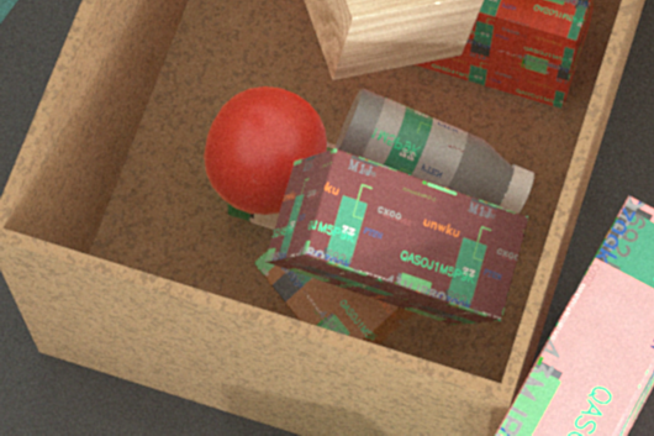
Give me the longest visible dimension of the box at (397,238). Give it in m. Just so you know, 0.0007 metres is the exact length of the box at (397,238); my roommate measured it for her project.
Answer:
0.0007 metres can't be right. It looks like about 0.14 metres.
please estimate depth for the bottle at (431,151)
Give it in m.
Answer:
1.42 metres.
